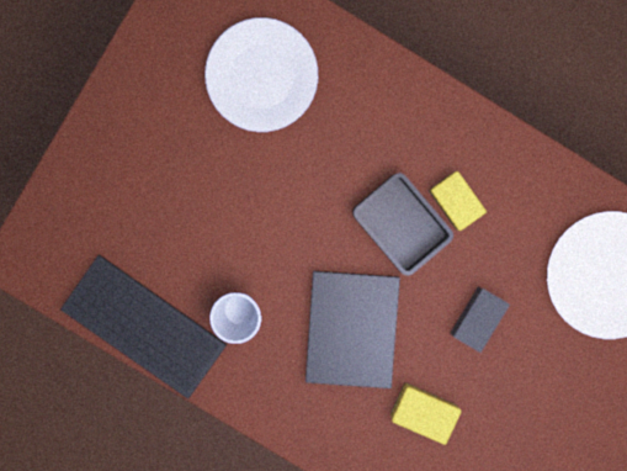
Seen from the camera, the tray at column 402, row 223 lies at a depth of 1.42 meters.
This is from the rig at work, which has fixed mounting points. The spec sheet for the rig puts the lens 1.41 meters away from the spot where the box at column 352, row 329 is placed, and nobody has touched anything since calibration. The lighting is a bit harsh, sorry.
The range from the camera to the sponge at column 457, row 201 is 1.39 meters.
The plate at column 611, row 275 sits 1.44 meters from the camera.
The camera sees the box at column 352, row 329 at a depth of 1.41 meters.
